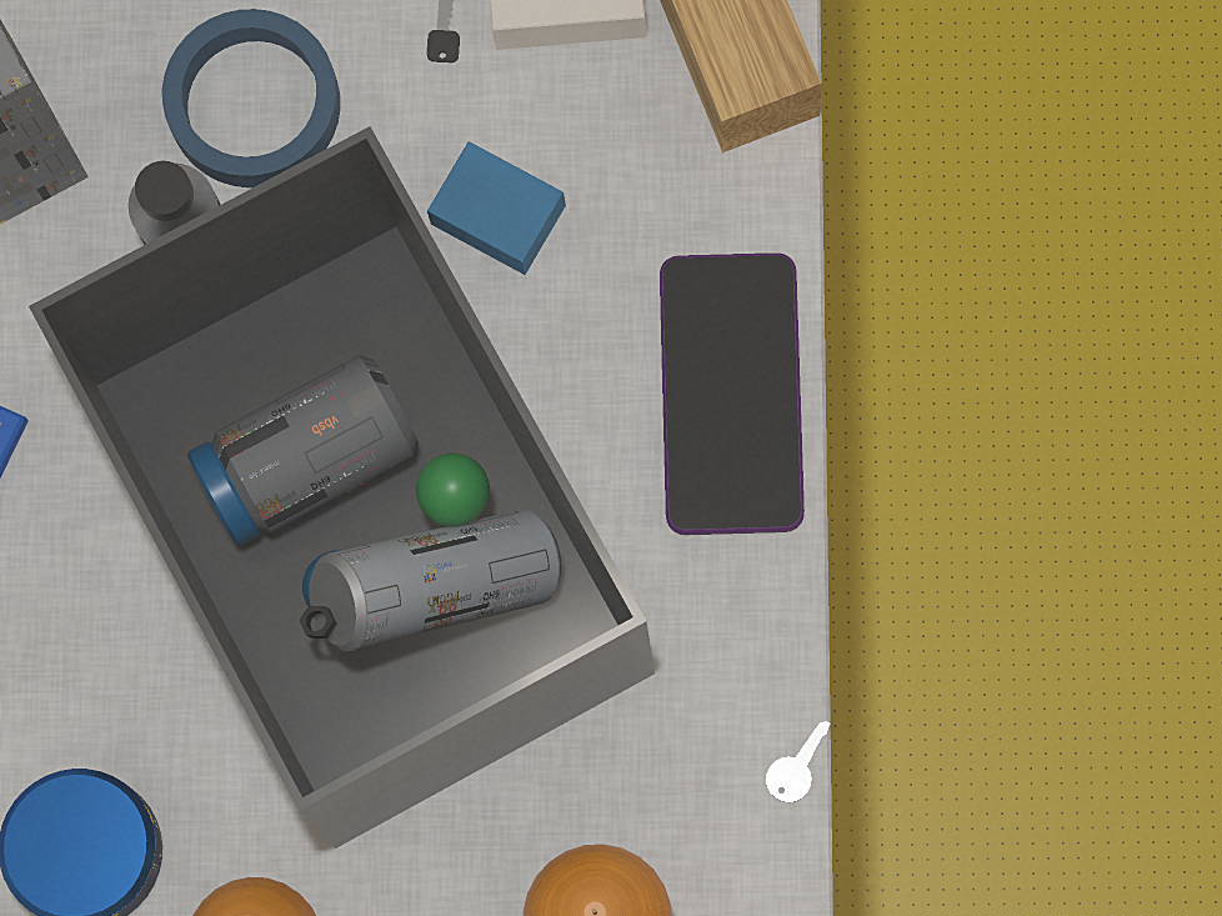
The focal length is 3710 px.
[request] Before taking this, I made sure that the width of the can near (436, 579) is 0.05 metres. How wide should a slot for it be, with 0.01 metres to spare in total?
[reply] Going by the figure you gave, it's 0.06 metres.
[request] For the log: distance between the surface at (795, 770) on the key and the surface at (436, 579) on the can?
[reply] It comes to 0.22 metres.
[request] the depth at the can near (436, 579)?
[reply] The camera is 1.92 metres from the can near (436, 579).
